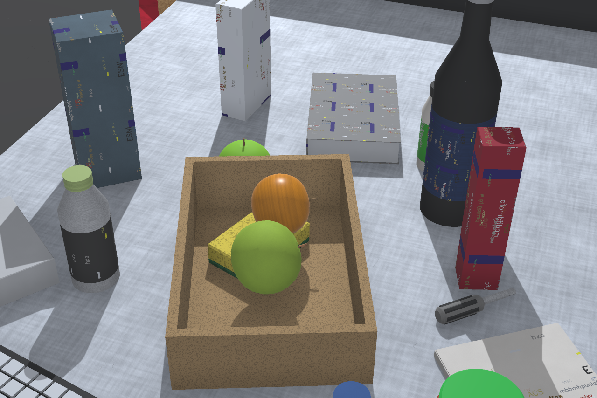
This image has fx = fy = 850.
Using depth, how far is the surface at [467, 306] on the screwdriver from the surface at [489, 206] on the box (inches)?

About 4.4 inches apart.

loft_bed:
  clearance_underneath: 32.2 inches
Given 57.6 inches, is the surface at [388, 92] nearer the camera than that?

yes

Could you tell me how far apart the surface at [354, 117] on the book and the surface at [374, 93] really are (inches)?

About 2.9 inches.

